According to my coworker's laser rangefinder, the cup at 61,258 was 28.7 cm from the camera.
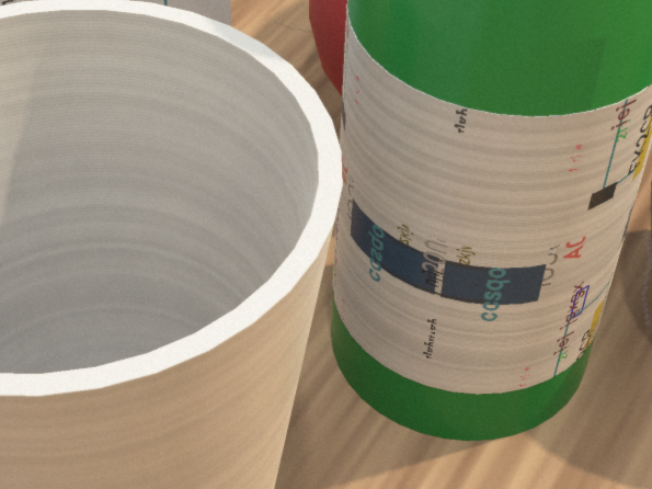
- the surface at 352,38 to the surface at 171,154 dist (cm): 4.6
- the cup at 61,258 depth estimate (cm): 28.7
